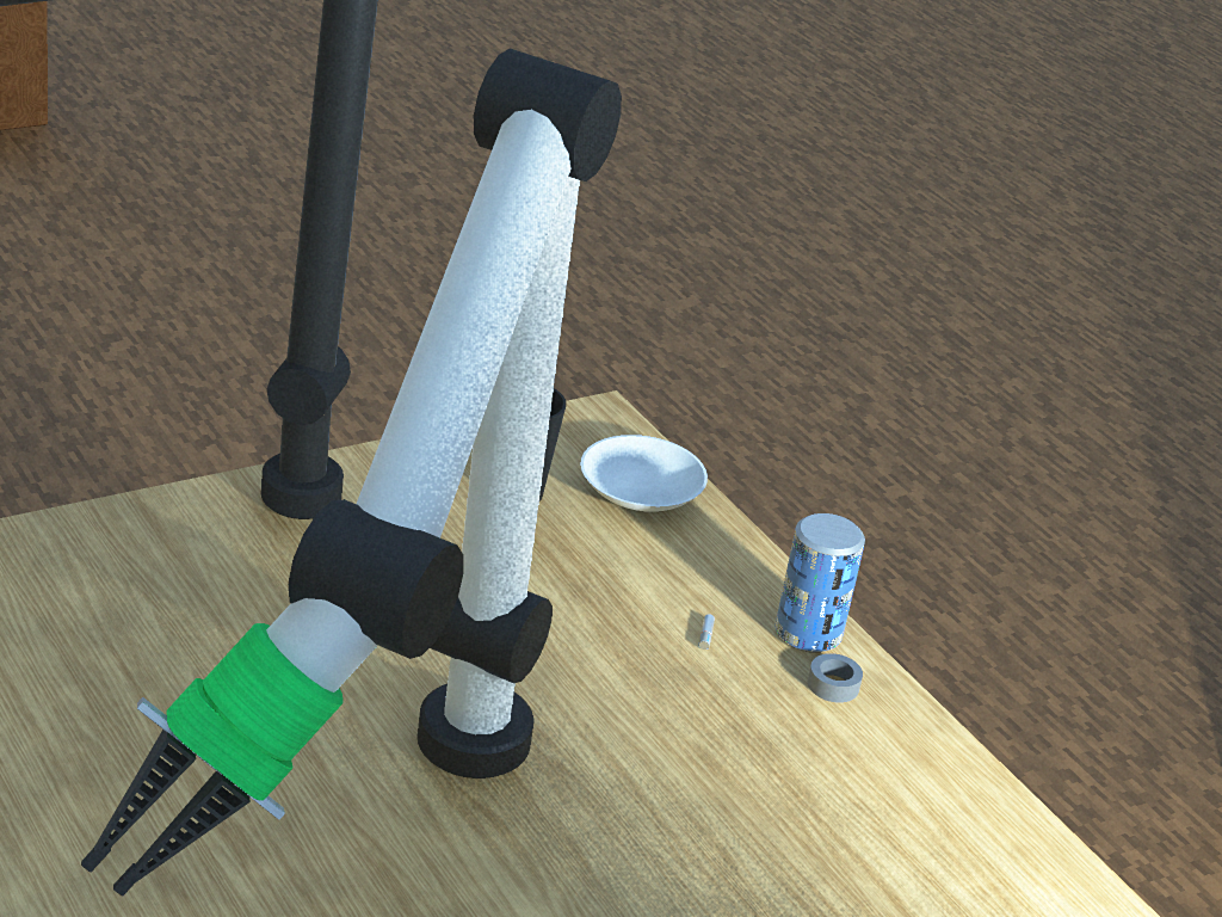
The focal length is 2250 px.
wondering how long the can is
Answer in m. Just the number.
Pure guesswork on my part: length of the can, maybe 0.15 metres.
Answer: 0.13
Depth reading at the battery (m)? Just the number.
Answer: 2.14
